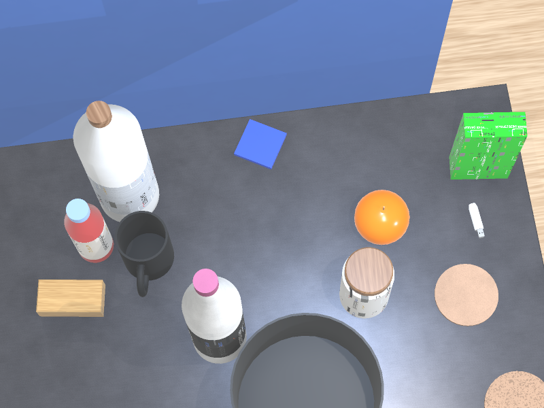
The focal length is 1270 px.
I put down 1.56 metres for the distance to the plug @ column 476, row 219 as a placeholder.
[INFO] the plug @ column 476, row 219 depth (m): 1.82
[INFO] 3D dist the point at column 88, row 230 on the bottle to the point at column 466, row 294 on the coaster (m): 0.54
